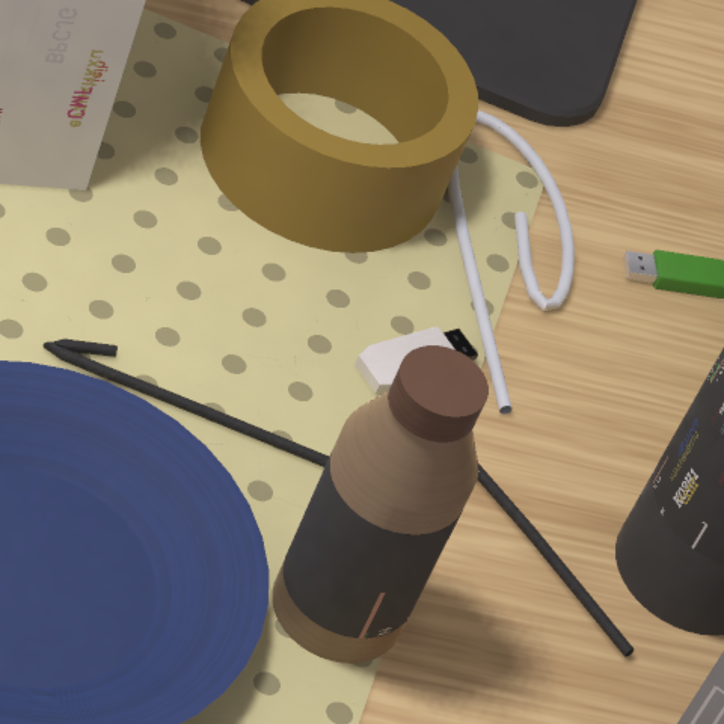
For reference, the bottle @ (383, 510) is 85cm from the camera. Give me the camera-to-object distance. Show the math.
Distance from the camera = 85.0 cm (from the question)
Answer: 85.0 cm
